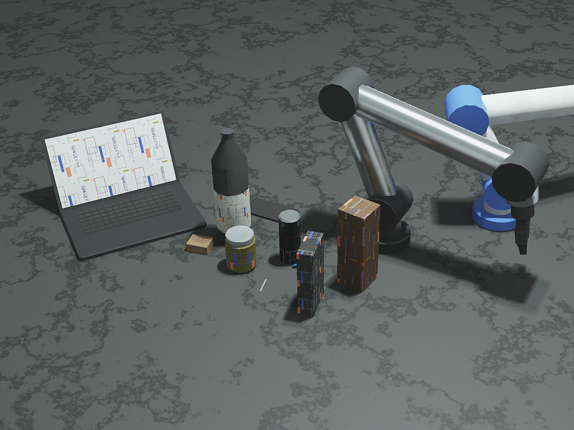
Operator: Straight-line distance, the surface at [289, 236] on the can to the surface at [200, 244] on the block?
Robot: About 0.24 metres.
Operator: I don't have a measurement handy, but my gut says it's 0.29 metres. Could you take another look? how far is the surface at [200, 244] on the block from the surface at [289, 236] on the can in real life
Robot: About 0.24 metres.
